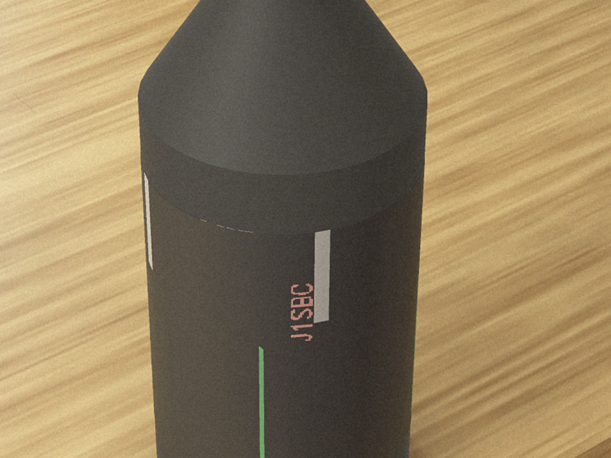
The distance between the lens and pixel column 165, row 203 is 45.4 cm.
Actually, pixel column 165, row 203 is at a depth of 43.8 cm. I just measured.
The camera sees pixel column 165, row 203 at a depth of 43.8 cm.
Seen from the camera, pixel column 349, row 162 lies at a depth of 42 cm.
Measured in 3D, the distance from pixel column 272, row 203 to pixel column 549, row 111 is 24.3 cm.
